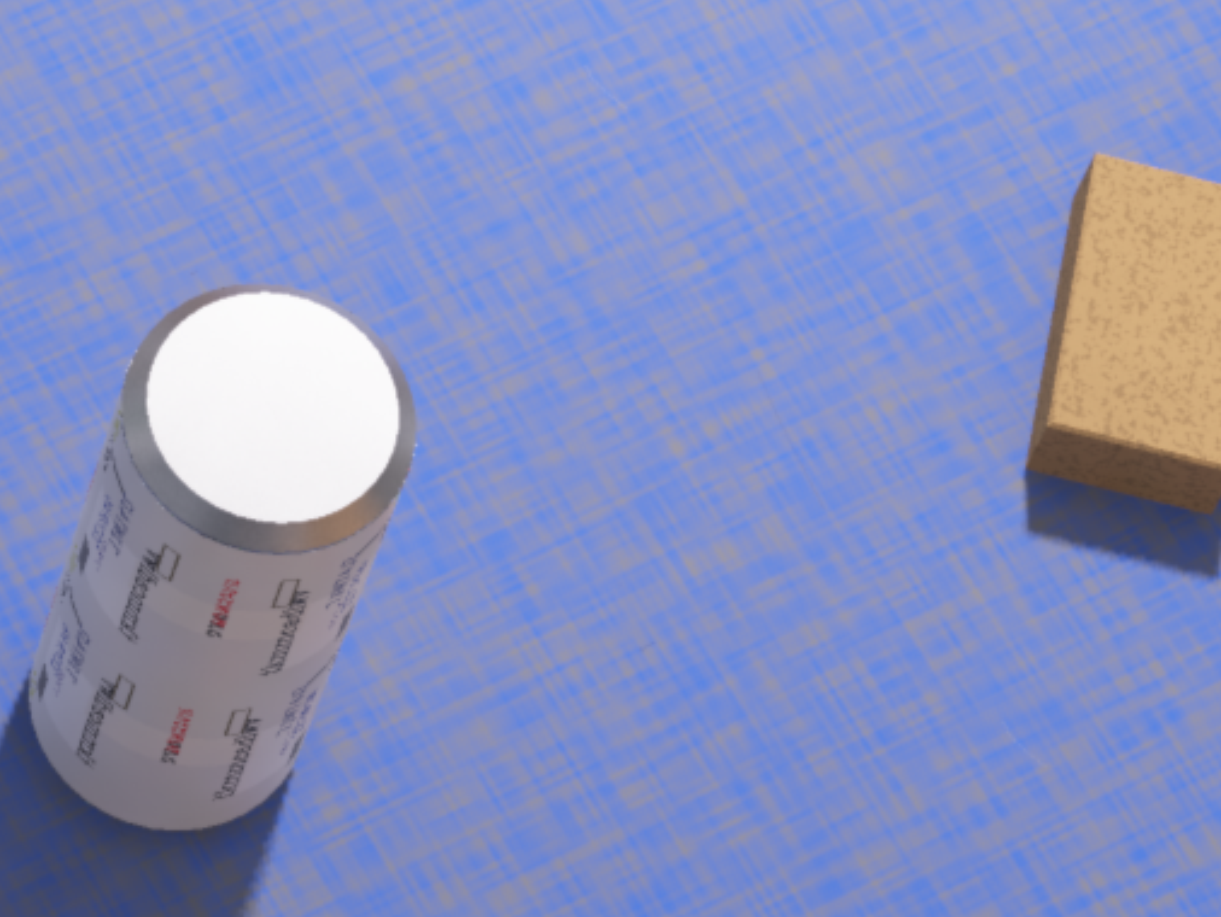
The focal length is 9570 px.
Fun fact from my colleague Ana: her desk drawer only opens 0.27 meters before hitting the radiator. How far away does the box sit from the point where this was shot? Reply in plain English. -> The camera is 1.85 meters from the box.
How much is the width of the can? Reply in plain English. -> The can: about 0.05 meters.
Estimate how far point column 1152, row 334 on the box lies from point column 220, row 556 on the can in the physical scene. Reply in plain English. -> ~0.25 meters
